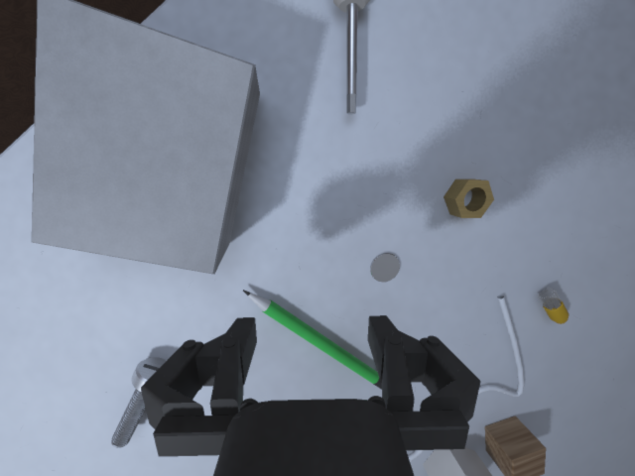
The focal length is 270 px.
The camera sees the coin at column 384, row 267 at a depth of 20 cm.
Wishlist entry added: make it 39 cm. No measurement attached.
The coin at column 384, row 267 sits 20 cm from the camera.
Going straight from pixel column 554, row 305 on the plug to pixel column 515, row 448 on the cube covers 14 cm.
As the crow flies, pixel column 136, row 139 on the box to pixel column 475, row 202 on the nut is 20 cm.
